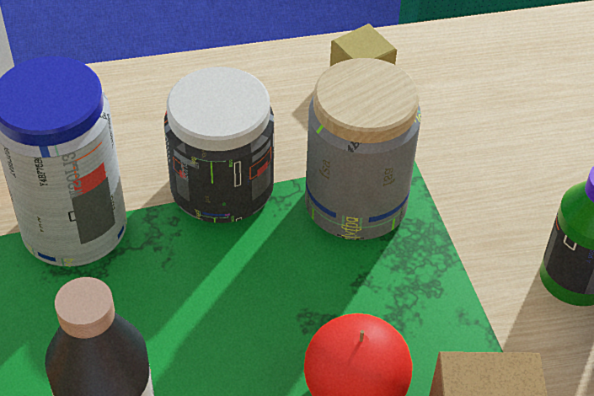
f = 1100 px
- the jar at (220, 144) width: 7.8 centimetres
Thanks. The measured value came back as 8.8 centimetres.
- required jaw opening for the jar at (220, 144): 8.8 centimetres
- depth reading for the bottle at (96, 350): 66.2 centimetres
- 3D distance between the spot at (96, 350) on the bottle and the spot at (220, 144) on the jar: 26 centimetres
